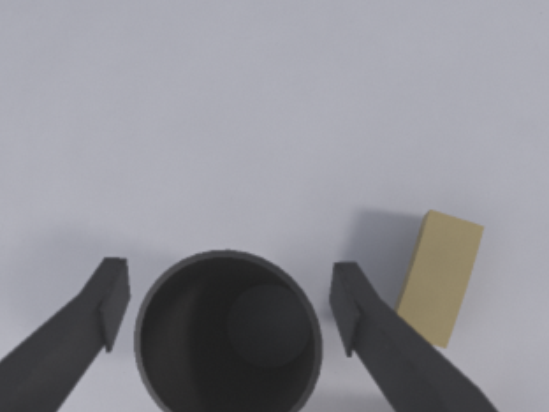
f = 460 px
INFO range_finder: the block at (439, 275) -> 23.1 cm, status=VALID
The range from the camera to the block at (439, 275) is 23.1 cm.
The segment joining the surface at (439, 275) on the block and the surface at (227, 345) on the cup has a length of 12.7 cm.
